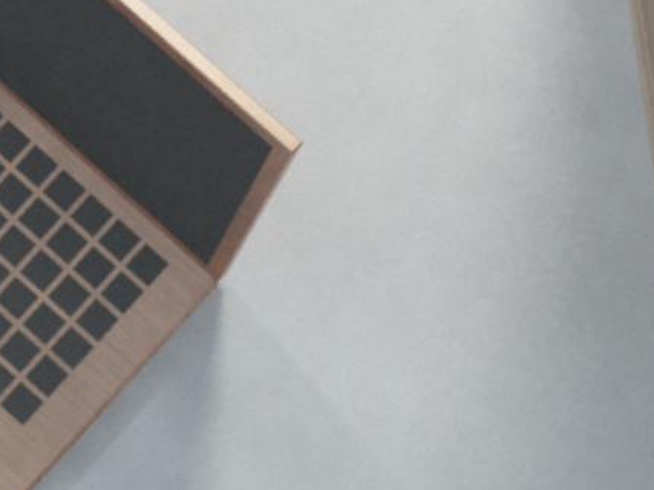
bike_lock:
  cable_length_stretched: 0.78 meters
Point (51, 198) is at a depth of 1.32 meters.
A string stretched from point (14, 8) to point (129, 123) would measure 0.08 meters.
